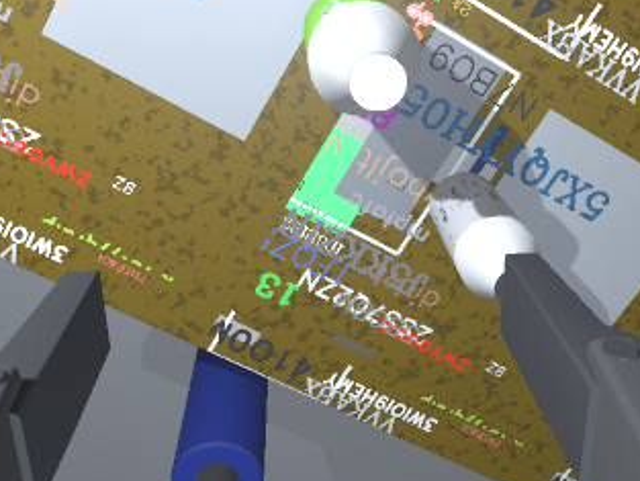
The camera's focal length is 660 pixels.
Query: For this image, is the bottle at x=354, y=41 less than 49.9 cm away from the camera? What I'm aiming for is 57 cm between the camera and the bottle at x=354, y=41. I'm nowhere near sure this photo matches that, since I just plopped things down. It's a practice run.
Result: yes
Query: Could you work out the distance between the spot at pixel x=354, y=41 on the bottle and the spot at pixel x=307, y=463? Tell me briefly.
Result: Estimated: 163.2 cm.
